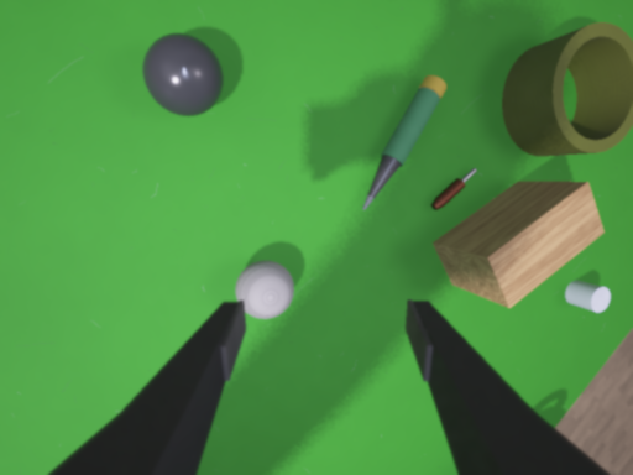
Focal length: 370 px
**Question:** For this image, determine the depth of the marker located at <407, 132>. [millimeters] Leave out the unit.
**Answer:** 275

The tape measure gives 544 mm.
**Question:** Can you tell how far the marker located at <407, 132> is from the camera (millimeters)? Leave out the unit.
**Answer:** 544

